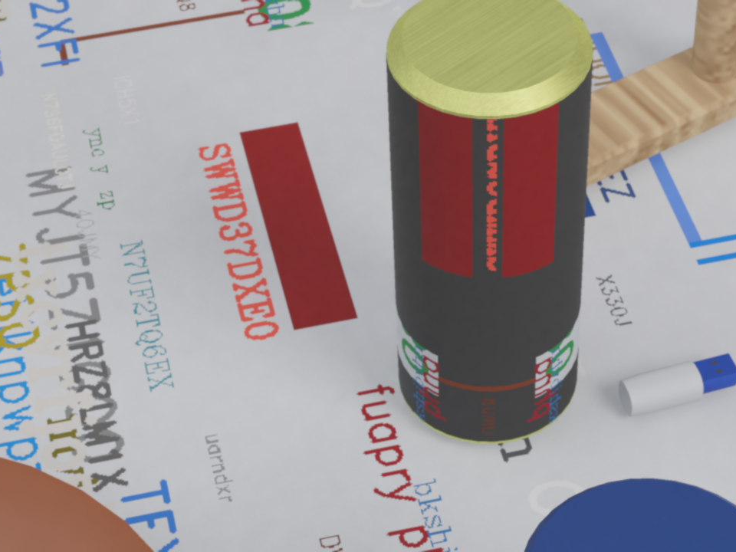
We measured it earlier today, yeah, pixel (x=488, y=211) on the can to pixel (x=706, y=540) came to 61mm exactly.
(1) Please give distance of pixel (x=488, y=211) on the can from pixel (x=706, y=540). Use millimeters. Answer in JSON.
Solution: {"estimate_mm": 61}
